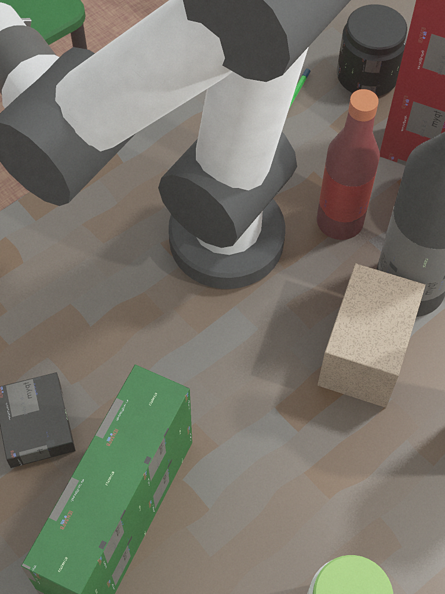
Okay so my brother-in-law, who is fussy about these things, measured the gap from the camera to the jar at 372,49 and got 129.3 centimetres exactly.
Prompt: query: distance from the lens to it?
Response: 129.3 centimetres.

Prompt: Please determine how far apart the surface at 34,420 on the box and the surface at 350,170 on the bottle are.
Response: Approx. 44.9 centimetres.

